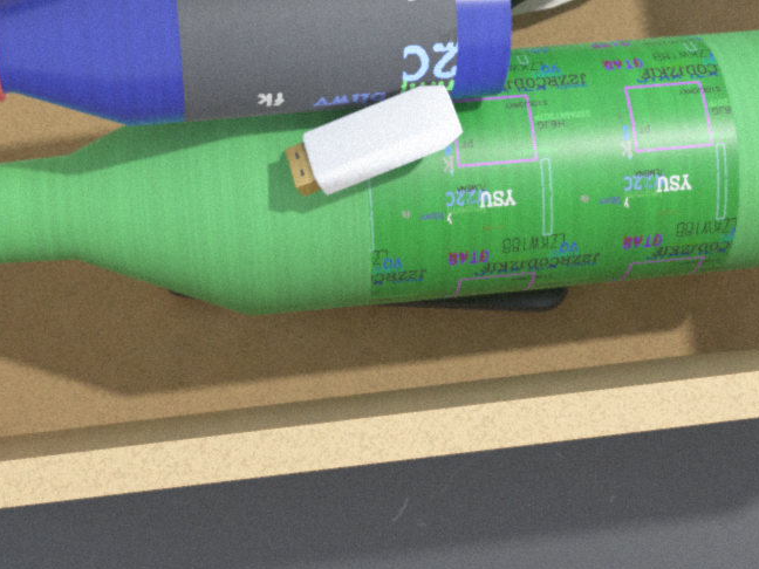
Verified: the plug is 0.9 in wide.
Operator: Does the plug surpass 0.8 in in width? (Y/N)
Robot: Y
